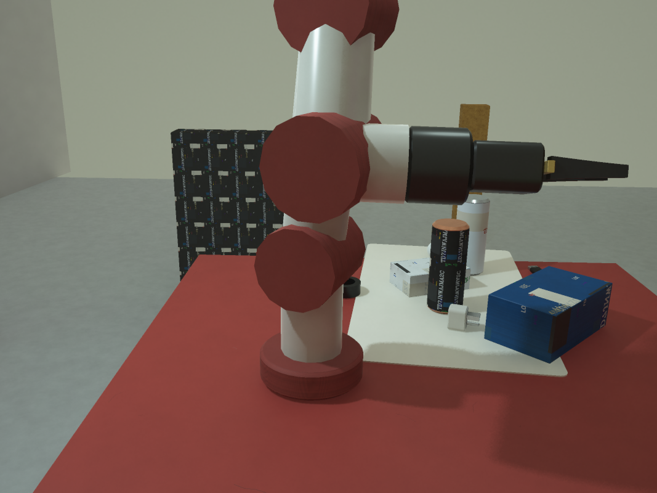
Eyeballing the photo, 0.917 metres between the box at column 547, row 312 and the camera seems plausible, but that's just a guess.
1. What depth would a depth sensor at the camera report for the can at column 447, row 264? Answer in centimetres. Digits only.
87.8
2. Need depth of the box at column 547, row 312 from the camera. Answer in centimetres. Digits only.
75.6
